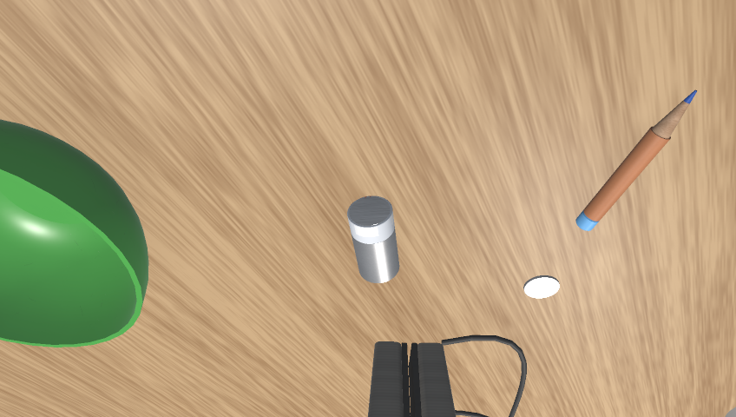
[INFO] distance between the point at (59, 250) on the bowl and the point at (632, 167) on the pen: 34.5 cm.
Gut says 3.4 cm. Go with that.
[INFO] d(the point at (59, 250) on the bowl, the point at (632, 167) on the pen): 34.5 cm.
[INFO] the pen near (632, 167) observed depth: 24.9 cm.
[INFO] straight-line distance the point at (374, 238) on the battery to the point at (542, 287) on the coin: 13.5 cm.
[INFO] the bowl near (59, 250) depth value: 31.4 cm.
